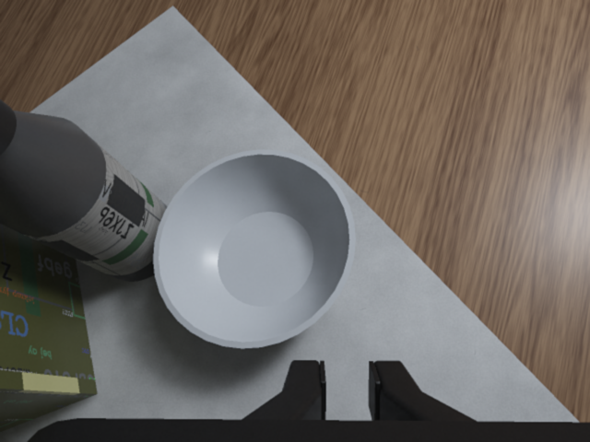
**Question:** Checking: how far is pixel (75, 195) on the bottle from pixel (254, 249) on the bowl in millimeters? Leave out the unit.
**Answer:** 105

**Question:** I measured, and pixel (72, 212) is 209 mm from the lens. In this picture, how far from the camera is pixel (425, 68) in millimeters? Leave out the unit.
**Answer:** 307

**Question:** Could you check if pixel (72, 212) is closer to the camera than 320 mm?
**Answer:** yes

